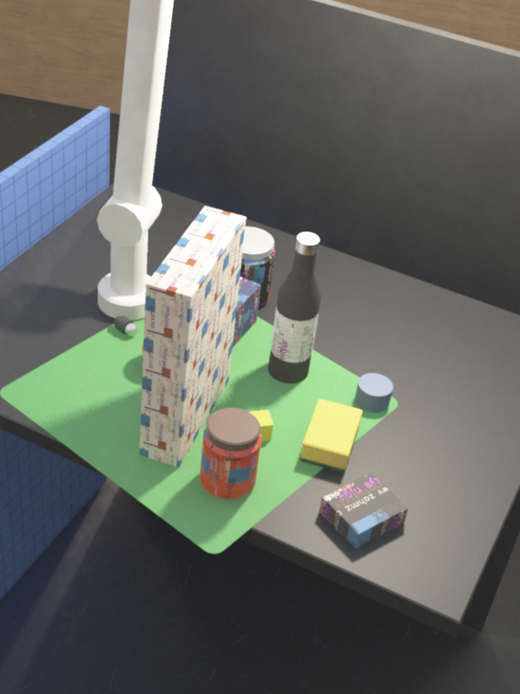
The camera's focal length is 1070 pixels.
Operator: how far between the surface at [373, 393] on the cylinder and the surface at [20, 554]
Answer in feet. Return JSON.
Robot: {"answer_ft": 3.4}
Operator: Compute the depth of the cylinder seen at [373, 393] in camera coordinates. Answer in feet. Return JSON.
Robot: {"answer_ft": 4.9}
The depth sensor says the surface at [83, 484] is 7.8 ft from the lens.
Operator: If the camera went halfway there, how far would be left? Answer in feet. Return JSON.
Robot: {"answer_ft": 3.9}
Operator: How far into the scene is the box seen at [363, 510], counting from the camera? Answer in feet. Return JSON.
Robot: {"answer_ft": 4.3}
